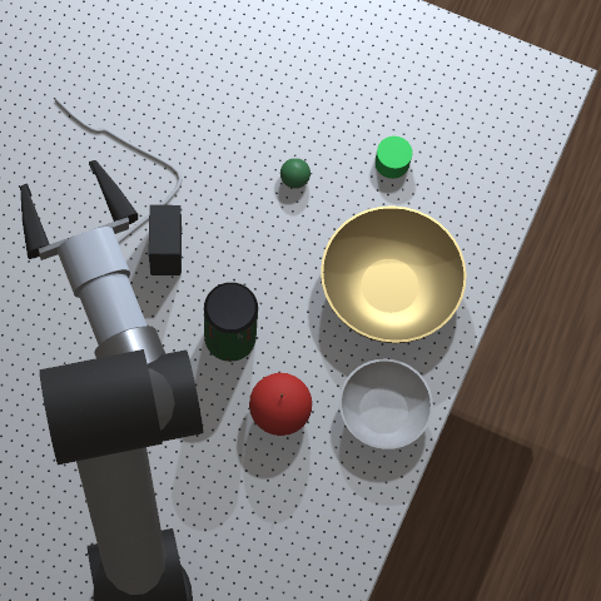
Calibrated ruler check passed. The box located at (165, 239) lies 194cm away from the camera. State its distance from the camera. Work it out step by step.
Depth ≈ 194.0 cm, as given
So the depth is 194.0 cm.
